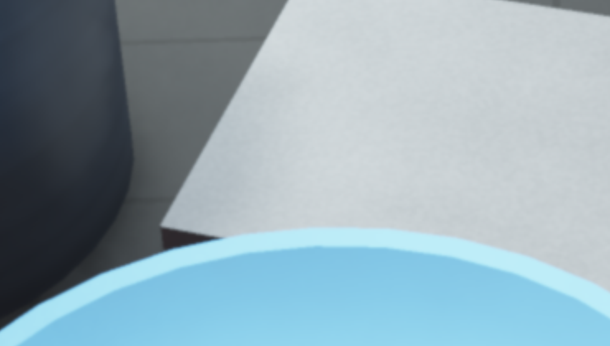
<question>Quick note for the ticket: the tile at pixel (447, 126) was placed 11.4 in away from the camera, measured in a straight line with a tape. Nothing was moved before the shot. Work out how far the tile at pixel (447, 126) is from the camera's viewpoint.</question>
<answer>It's 11.4 in away.</answer>
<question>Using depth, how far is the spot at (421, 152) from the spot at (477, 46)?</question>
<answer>Straight line: 0.9 in.</answer>
